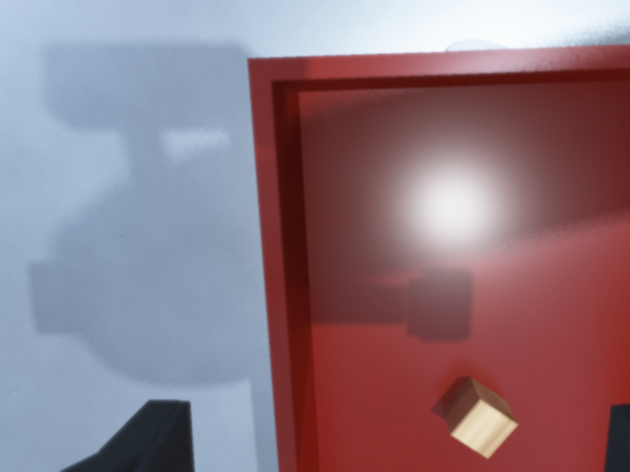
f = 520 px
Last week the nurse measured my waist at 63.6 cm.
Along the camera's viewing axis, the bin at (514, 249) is 20.6 cm out.
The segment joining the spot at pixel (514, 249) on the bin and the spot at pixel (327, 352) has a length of 9 cm.
